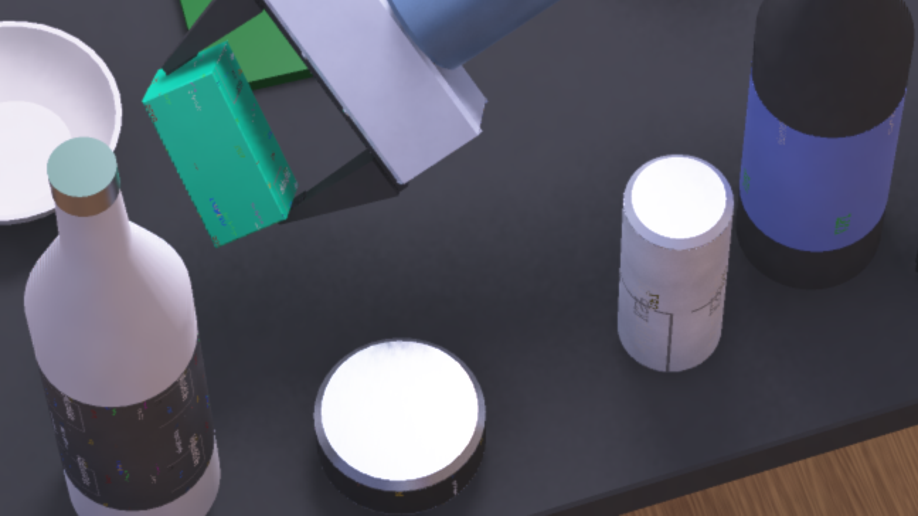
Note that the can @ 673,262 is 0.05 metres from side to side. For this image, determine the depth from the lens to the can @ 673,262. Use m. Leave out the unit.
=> 1.69
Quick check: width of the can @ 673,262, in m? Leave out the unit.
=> 0.05
